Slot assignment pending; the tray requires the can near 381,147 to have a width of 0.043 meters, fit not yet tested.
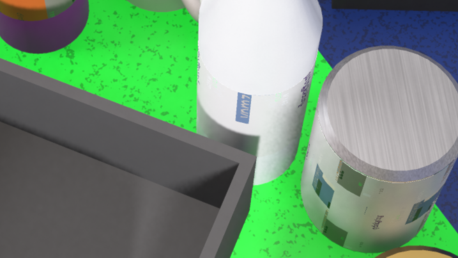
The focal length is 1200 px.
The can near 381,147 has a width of 0.072 meters.
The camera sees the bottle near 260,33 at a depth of 0.551 meters.
